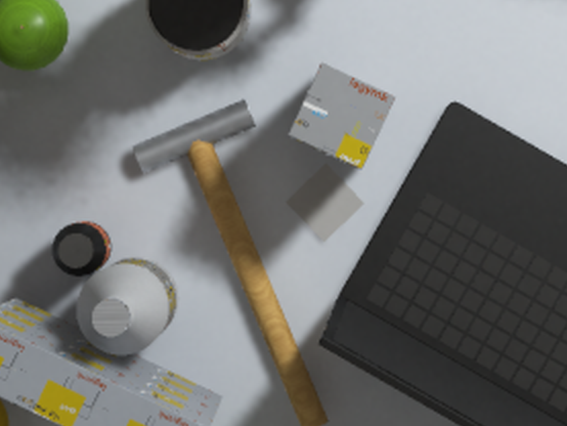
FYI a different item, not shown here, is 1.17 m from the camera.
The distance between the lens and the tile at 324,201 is 2.4 m.
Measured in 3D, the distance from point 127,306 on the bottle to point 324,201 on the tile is 0.33 m.
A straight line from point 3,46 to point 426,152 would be 0.39 m long.
